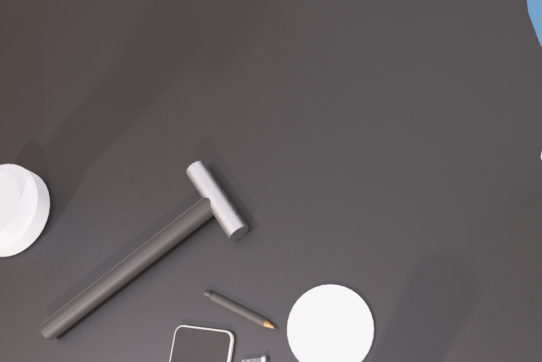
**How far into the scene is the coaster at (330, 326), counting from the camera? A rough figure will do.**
Depth: 74 cm.

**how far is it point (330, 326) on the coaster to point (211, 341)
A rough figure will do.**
14 cm

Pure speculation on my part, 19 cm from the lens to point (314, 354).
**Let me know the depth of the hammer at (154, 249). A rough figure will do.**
Estimated at 81 cm.

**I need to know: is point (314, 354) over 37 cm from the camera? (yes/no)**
yes

